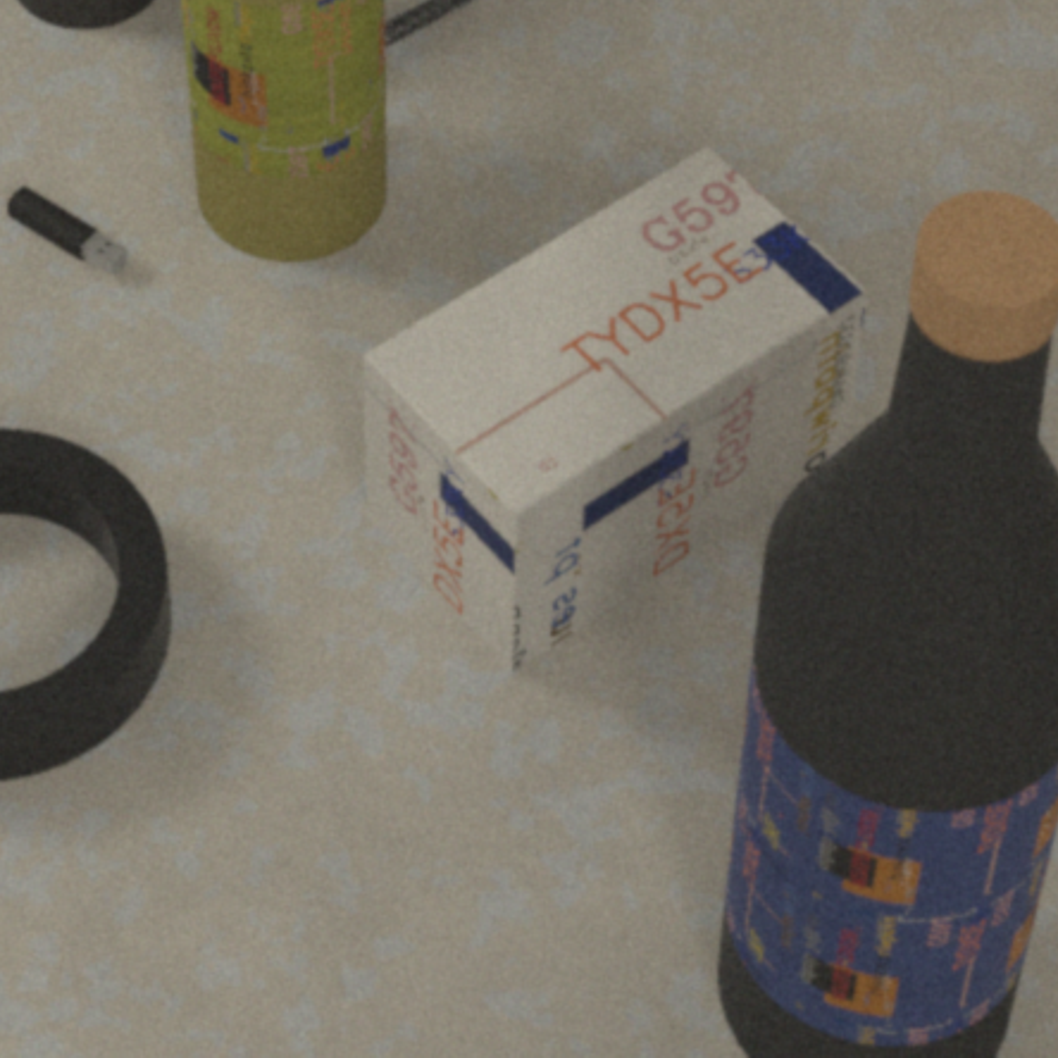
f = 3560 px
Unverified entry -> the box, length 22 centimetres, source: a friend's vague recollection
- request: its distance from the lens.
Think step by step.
Physical span ≈ 14.7 cm
Edge pixels: (393, 543), (828, 255)
Span in pixels = sqrt((828 - 393)^2 + (543 - 255)^2) = 522 px
Depth = focal length * physical span / span in pixels = 3560 * 14.7 / 522 = 100.3 cm
